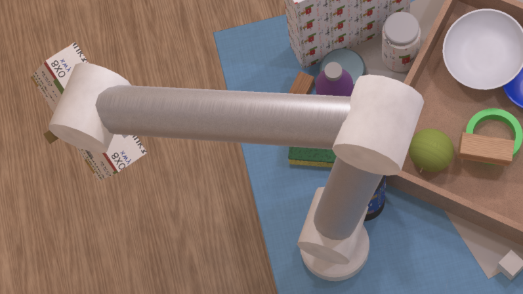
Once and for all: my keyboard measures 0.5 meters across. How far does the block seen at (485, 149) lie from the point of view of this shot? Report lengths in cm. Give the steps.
Physical size: about 9.4 cm
Endpoints: (459, 145), (513, 153)
Apparent size = sqrt((513 - 459)^2 + (153 - 145)^2) = 55 px
Focal length: about 1340 px
Distance from the camera = focal length * physical size / apparent size = 1340 * 9.4 / 55 = 229.0 cm
